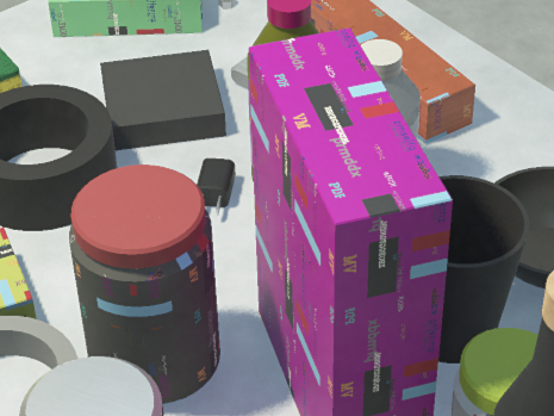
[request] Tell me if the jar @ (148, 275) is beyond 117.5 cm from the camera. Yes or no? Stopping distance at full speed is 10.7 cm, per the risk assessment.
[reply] no
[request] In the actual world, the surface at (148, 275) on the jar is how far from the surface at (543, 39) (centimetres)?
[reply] That's roughly 169.5 cm.
